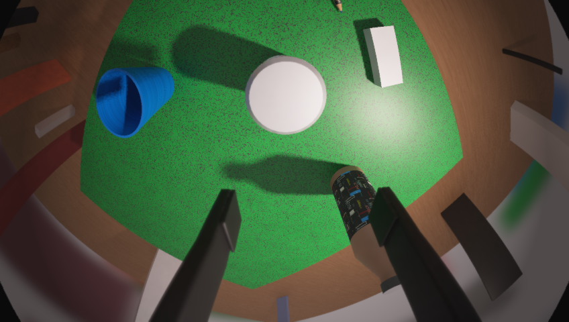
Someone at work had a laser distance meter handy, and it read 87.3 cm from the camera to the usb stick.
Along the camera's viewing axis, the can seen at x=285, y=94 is 14.2 cm out.
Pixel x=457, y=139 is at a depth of 31.1 cm.
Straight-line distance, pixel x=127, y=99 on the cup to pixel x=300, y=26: 26 cm.
